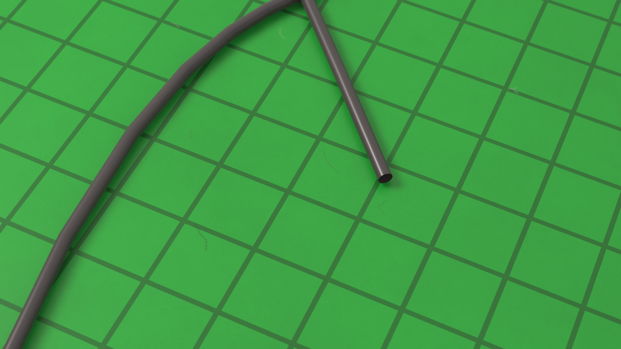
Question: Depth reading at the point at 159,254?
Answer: 0.366 m

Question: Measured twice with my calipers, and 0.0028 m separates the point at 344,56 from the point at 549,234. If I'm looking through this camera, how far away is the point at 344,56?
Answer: 0.423 m

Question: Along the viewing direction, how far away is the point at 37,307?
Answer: 0.347 m

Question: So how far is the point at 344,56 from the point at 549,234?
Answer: I think there's been a mix-up: it looks like 0.106 m, not 0.0028 m.

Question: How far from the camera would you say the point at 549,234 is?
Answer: 0.377 m

